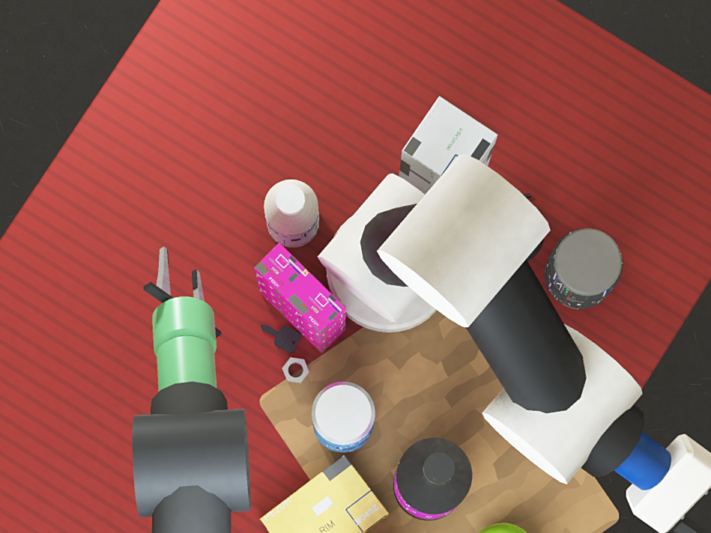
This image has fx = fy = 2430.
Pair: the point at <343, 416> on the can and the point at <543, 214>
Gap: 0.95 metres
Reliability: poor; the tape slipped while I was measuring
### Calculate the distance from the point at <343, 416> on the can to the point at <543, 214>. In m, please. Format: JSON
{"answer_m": 0.34}

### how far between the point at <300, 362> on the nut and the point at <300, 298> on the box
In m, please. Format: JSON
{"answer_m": 0.18}

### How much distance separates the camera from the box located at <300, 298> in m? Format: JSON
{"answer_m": 2.47}

